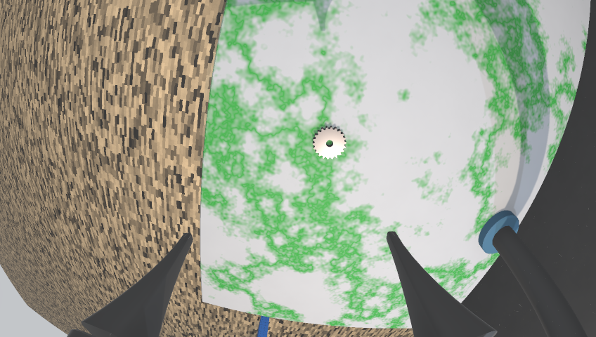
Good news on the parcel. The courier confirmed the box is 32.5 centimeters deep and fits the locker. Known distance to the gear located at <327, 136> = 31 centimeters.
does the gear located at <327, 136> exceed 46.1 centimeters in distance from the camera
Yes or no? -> No
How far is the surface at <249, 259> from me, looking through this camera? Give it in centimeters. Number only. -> 41.2
